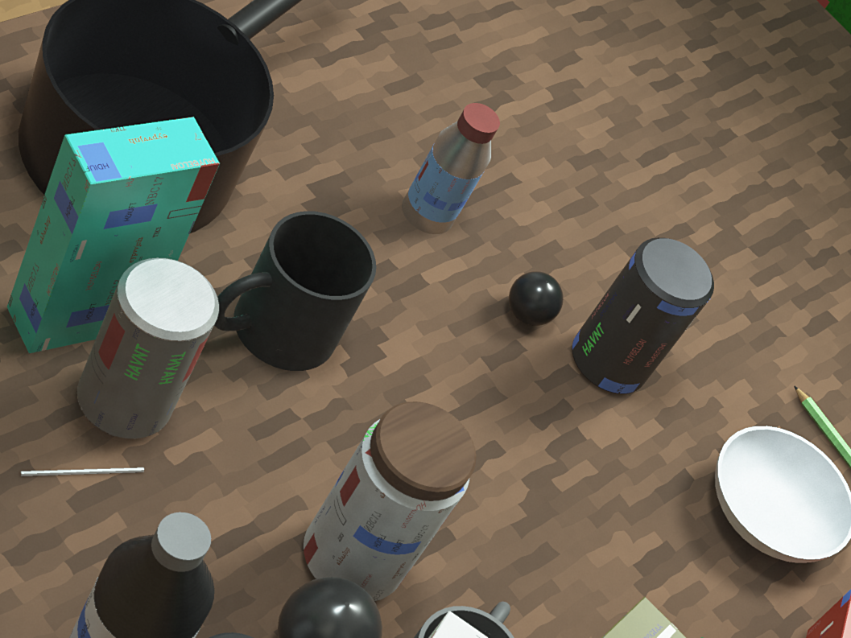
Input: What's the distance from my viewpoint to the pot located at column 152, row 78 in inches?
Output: 58.2in
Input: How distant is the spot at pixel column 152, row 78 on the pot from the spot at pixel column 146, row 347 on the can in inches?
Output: 13.9in
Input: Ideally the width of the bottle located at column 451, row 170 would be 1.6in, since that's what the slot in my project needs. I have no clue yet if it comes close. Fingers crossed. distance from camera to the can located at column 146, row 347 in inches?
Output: 47.1in
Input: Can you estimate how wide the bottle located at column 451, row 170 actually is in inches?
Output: 1.7in
